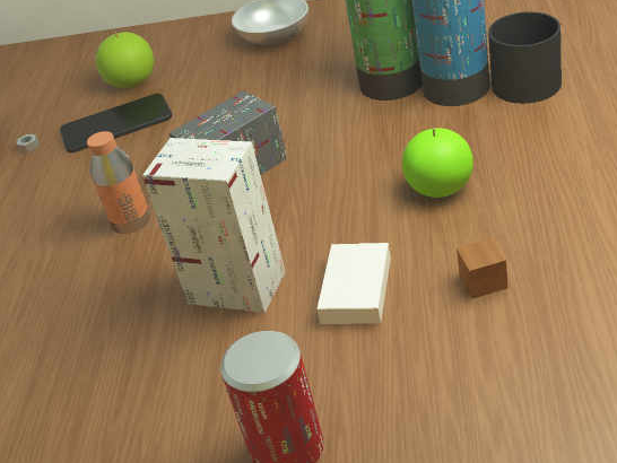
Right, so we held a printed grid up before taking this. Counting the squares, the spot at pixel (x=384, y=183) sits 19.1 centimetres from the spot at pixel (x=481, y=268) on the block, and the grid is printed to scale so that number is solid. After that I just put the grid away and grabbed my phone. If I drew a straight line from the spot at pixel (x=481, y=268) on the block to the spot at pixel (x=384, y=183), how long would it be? 19.1 centimetres
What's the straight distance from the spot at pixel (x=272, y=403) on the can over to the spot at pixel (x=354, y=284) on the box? 19.4 centimetres
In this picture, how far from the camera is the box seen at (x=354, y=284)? 79.8 centimetres
